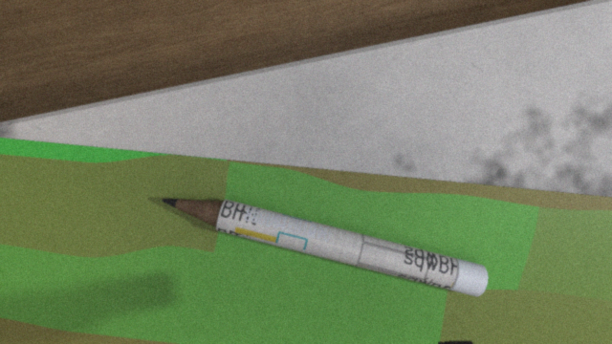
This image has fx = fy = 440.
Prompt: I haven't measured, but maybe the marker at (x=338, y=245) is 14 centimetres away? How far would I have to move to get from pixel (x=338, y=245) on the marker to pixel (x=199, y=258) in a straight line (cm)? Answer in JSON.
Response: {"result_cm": 6.2}

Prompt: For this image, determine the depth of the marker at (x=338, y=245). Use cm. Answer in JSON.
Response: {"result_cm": 17.7}

